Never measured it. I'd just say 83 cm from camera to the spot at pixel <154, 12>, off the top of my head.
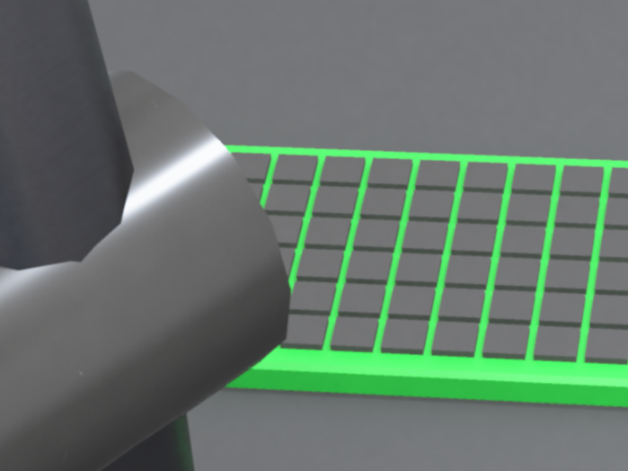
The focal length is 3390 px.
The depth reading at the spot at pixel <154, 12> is 145.9 cm.
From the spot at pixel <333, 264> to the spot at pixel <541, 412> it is 10.5 cm.
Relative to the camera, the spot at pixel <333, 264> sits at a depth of 129.6 cm.
